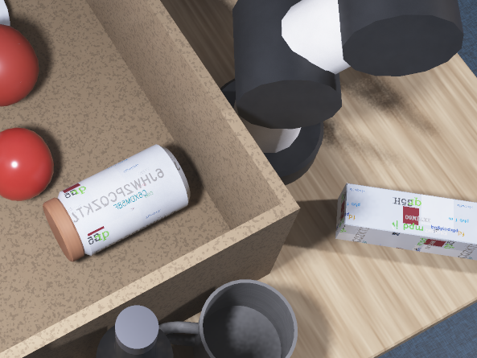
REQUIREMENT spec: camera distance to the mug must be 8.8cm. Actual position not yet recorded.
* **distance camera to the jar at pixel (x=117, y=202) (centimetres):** 84.8
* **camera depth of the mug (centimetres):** 86.2
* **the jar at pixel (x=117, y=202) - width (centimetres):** 6.5
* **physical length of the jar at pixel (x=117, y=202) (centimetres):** 13.3
